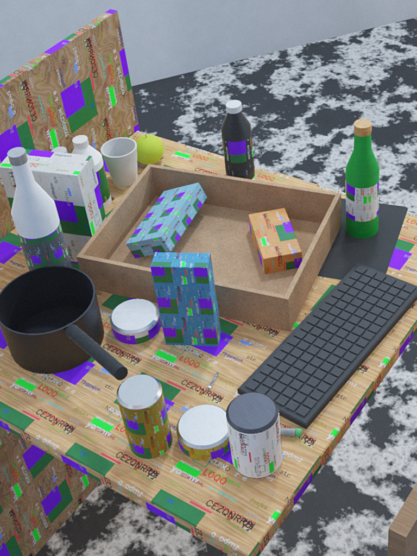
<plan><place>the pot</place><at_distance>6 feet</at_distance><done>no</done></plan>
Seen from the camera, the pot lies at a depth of 5.3 feet.
